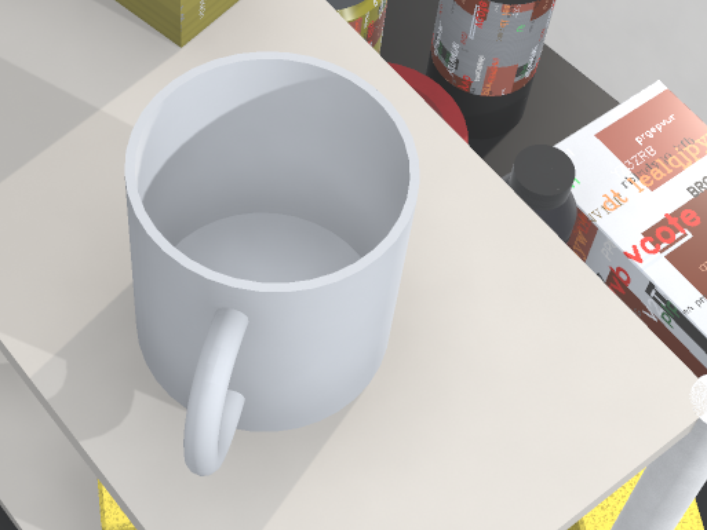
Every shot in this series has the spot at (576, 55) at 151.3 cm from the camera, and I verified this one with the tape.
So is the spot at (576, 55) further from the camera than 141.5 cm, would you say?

yes

